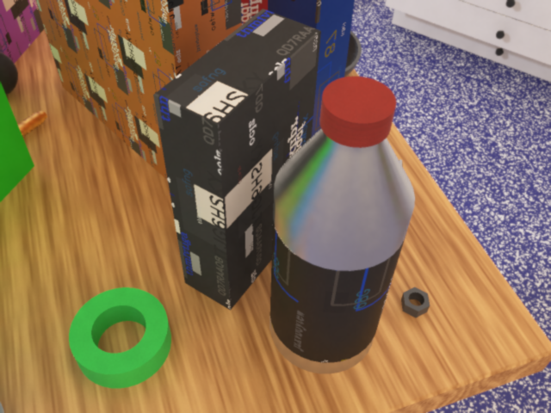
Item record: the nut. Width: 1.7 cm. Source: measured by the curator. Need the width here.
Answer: 1.7 cm
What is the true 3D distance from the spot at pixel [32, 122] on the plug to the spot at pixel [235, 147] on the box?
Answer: I get 26.1 cm.
